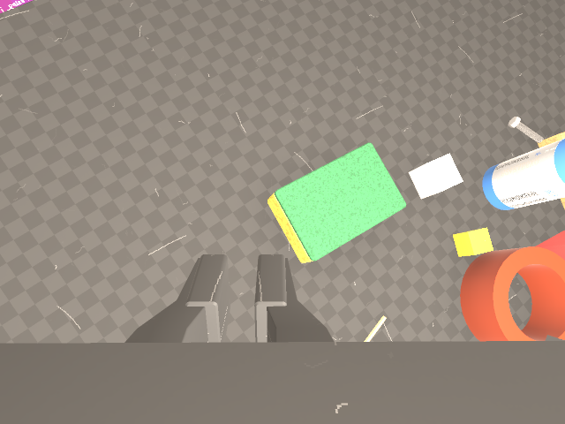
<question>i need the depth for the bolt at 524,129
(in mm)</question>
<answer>477 mm.</answer>
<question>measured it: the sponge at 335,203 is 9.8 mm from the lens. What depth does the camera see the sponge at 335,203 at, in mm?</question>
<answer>That 9.8 mm doesn't fit this picture. I'd estimate 367 mm.</answer>
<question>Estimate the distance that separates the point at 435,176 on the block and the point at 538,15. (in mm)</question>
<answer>317 mm.</answer>
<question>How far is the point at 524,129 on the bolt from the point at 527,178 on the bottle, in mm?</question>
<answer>112 mm.</answer>
